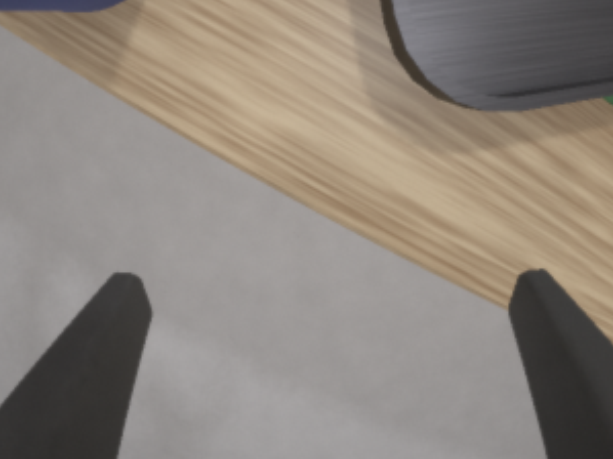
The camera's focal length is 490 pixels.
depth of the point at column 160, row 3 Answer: Maybe 13.2 centimeters.
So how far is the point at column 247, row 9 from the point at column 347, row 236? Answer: approx 74.1 centimeters
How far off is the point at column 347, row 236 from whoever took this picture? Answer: Close to 86.3 centimeters.
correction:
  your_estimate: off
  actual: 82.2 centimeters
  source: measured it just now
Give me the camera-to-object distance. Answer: That's 82.2 centimeters.
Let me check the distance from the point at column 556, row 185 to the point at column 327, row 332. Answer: Straight line: 76.5 centimeters.
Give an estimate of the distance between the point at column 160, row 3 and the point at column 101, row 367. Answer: I get 10.1 centimeters.
